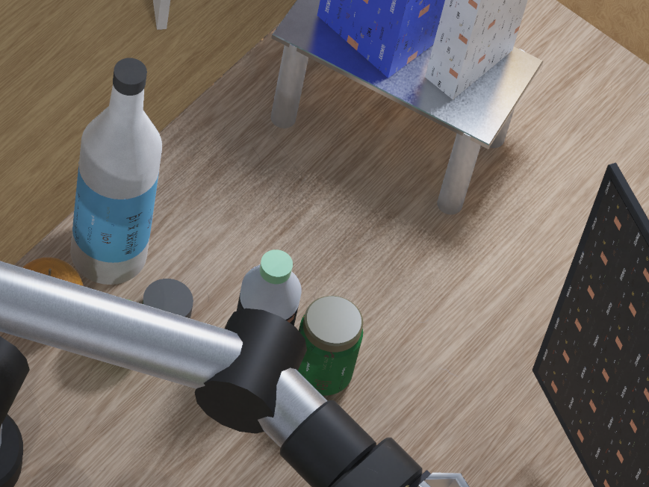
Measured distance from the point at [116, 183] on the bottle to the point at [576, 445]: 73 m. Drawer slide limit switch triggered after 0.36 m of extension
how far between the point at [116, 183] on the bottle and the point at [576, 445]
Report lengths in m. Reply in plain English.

I think there's been a mix-up: it looks like 0.49 m, not 73 m.

